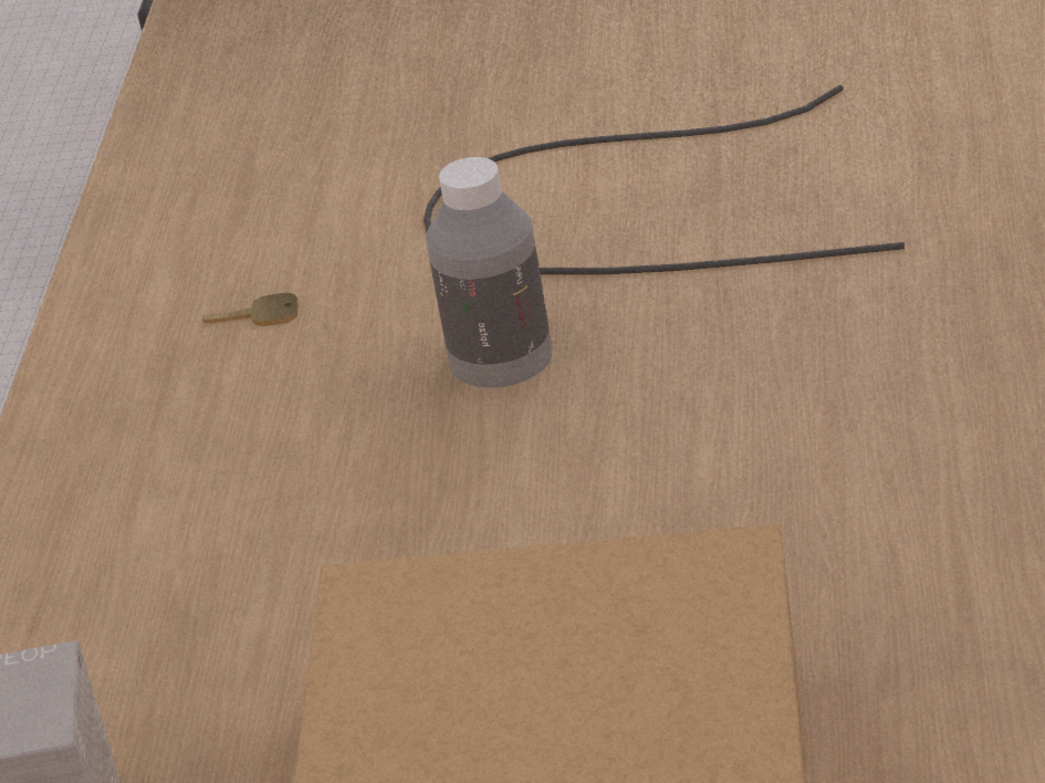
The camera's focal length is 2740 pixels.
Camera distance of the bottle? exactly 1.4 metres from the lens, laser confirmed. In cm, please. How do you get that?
Distance = 140.0 cm (given)
Answer: 140.0 cm
